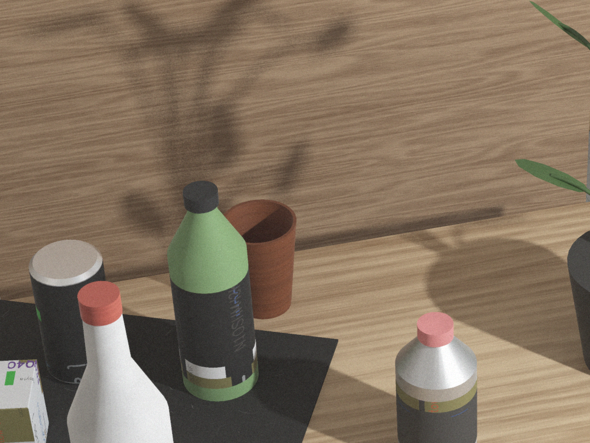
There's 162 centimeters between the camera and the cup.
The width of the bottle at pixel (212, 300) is 7 centimeters.
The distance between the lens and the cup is 162 centimeters.
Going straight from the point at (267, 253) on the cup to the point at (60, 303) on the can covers 20 centimeters.
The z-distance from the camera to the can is 155 centimeters.
